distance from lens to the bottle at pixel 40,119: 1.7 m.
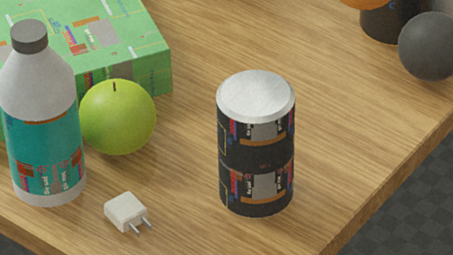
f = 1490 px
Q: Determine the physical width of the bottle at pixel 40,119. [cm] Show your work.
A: Depth = 170.0 cm (as stated)
Opposite edges: (1, 119), (77, 106)
Size in the image = sqrt((77 - 1)^2 + (119 - 106)^2) = 77 px
Real size = depth * size in the image / focal length = 170.0 * 77 / 1490 = 8.8 cm
